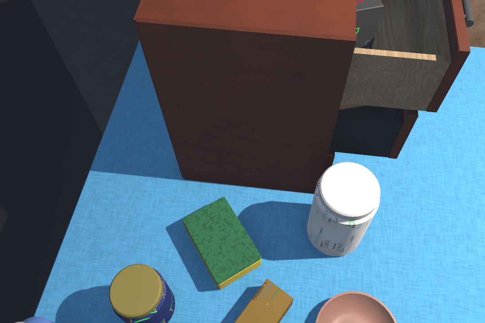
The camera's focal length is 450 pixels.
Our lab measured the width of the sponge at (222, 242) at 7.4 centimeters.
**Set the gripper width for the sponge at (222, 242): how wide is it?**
7.4 centimeters

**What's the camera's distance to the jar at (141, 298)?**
55.7 centimeters

